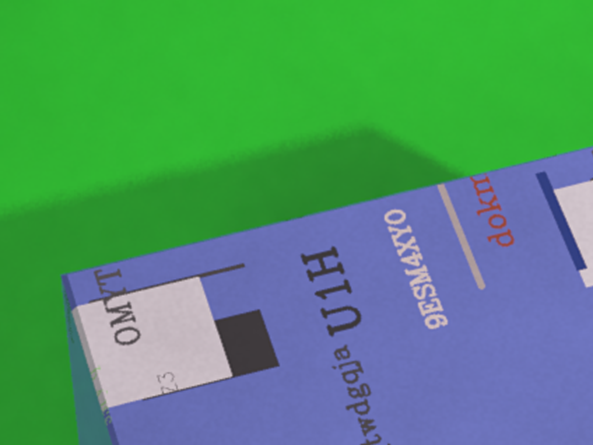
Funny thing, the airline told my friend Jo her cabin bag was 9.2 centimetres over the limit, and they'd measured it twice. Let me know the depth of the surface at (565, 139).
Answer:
around 47.9 centimetres
